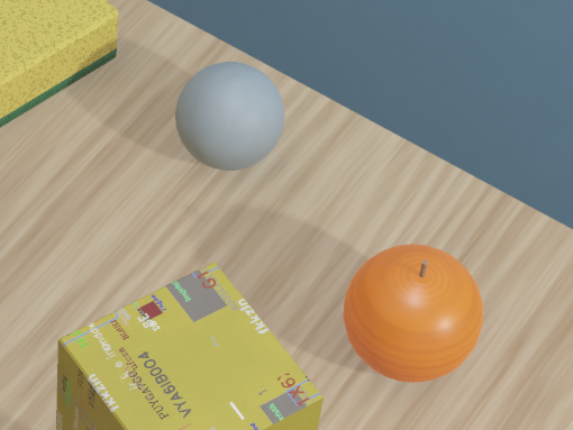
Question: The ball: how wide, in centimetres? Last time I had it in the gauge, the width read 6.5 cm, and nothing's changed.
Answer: 6.5 cm.

